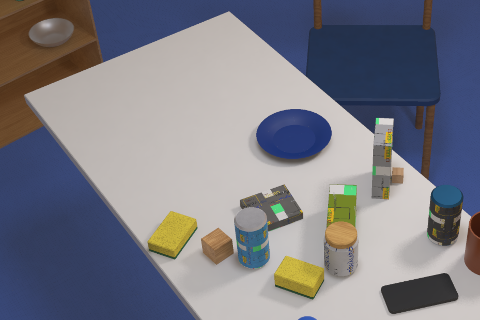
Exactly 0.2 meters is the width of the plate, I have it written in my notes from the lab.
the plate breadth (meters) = 0.2
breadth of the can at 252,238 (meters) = 0.07
